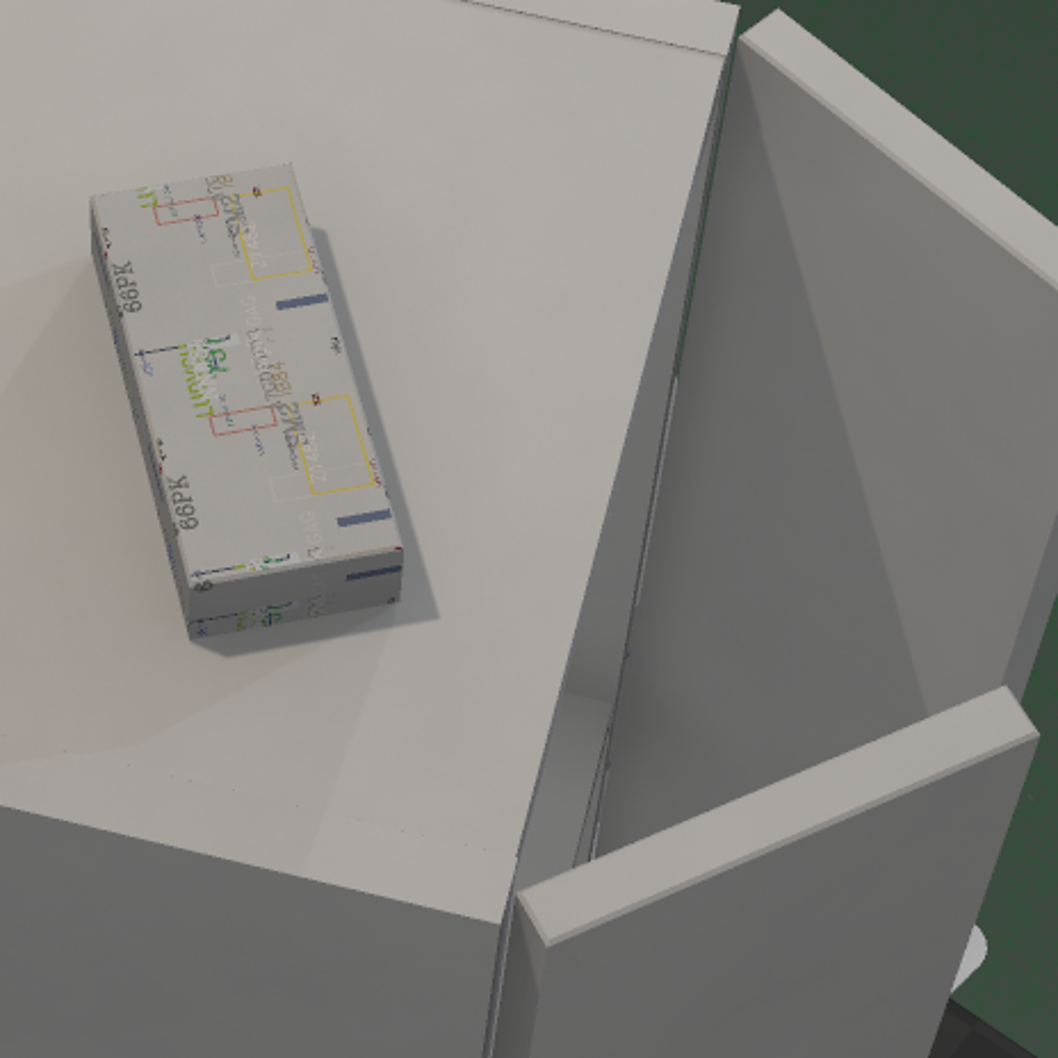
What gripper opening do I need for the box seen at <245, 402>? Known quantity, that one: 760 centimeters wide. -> It looks closer to 4.9 centimeters, so I'd double-check that 760 centimeters.
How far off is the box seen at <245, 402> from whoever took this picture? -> The box seen at <245, 402> sits about 86.1 centimeters away.
